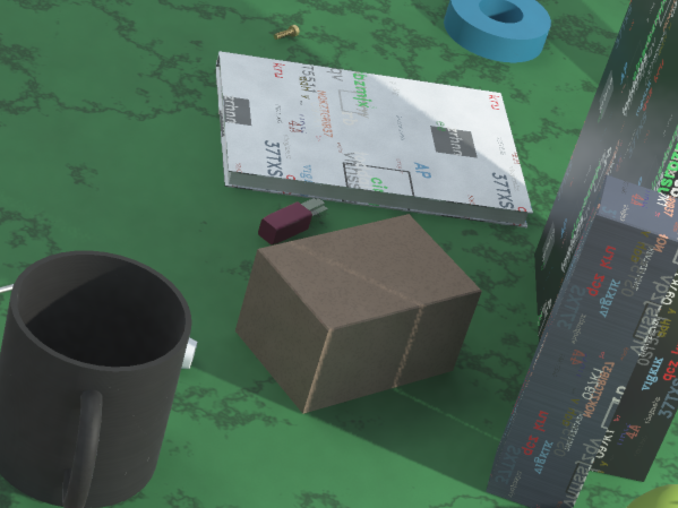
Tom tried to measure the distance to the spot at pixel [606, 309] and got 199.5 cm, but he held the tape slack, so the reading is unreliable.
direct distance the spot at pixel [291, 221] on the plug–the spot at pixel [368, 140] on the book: 11 cm
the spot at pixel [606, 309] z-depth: 97.9 cm
